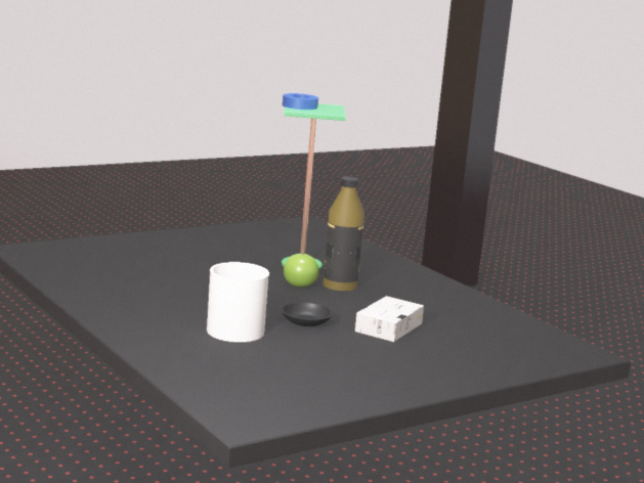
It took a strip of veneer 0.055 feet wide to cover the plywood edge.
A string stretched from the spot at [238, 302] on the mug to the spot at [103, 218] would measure 13.1 feet.
